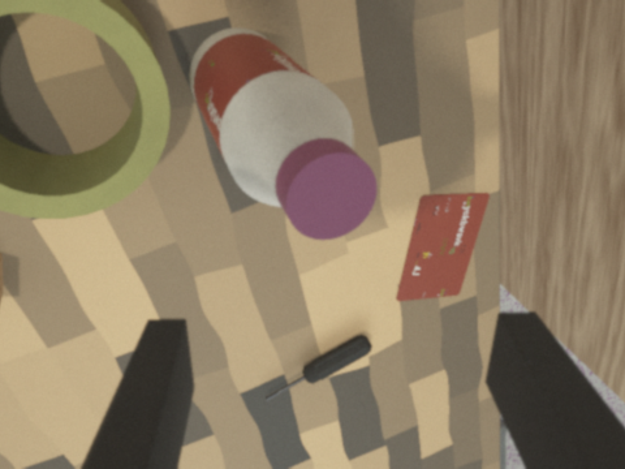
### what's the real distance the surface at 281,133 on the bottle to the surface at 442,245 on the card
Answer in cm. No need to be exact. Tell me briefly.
24 centimetres

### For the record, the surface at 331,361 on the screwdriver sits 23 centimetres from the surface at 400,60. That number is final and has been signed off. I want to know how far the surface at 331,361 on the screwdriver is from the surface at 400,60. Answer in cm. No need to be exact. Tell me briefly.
Based on your figure, 23 centimetres.

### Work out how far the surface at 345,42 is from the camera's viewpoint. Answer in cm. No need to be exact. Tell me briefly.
32 centimetres.

